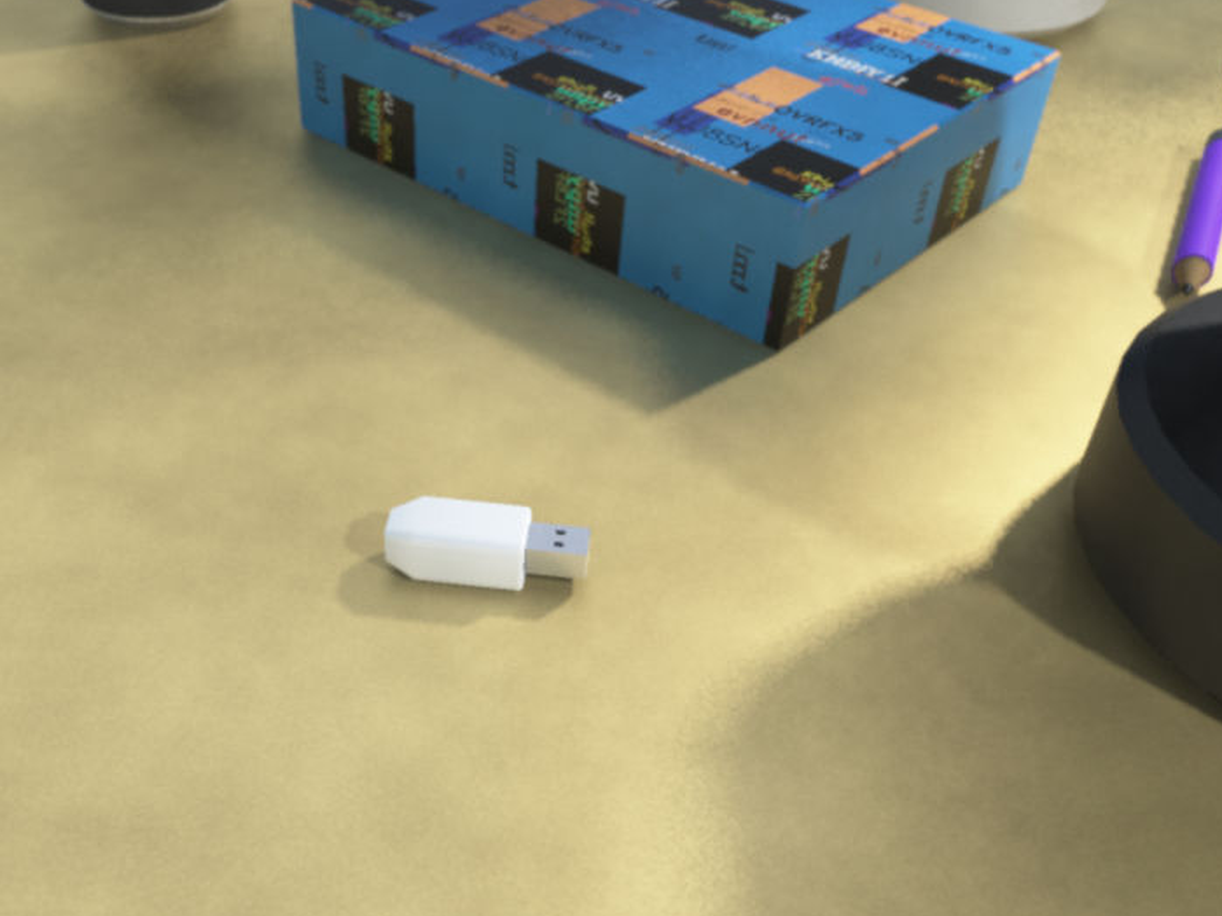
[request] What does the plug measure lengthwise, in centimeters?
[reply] 3.9
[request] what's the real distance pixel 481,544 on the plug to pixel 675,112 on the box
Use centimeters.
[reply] 14.1
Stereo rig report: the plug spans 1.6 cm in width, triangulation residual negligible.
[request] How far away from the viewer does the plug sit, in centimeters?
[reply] 26.2
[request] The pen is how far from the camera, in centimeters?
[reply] 37
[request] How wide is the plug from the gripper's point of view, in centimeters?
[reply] 1.6
